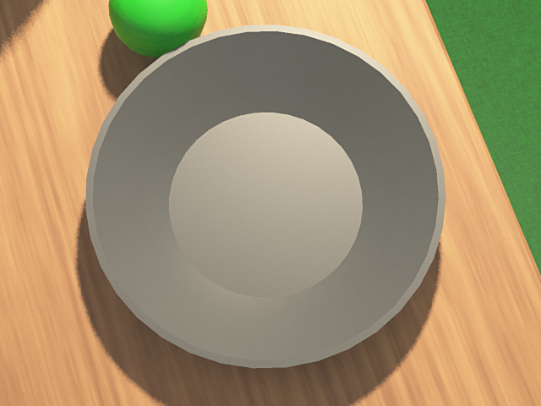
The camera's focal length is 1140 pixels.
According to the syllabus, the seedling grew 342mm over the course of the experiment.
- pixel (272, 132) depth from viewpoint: 494mm.
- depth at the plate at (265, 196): 486mm.
